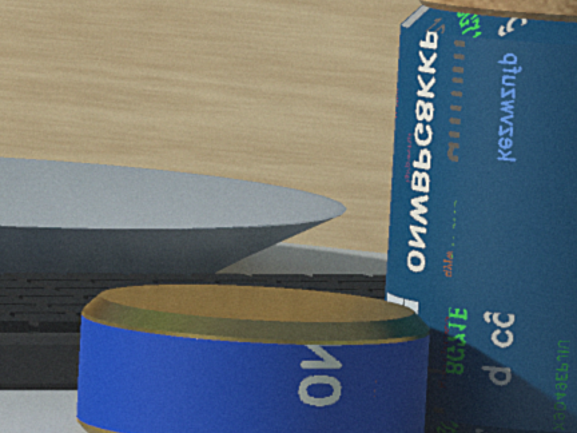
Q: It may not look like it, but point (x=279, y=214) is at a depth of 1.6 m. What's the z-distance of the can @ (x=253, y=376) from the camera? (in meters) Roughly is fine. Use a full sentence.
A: The can @ (x=253, y=376) has a depth from the camera of 1.2 m.
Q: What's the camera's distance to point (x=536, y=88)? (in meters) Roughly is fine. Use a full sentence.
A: The range from the camera to point (x=536, y=88) is 1.3 m.
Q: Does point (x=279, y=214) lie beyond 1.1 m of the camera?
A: yes
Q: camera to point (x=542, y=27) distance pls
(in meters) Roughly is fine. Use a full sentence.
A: Point (x=542, y=27) sits 1.3 m from the camera.
